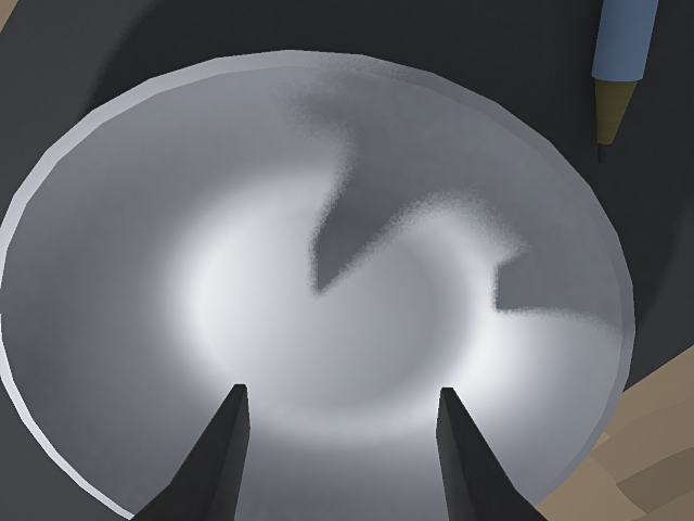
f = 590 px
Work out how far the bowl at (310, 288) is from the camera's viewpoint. 17.2 cm
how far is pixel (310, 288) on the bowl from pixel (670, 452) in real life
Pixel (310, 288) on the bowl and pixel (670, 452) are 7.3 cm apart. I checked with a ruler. 7.3 cm
